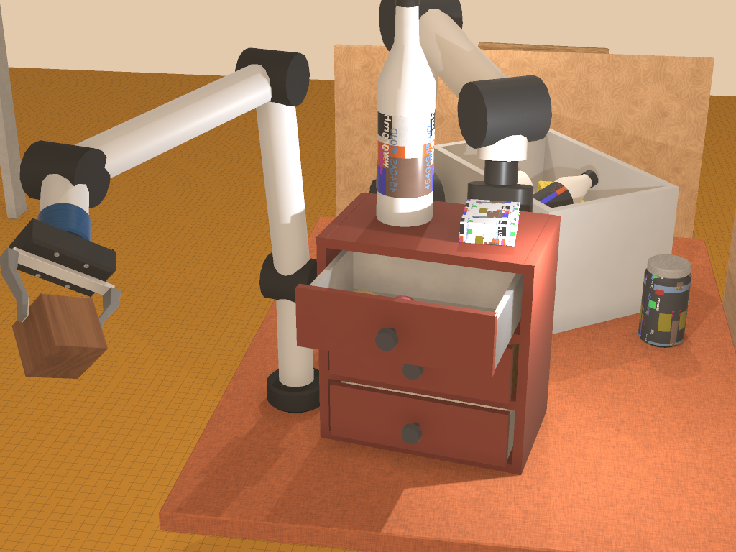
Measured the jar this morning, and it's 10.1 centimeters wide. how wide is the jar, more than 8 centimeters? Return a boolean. true
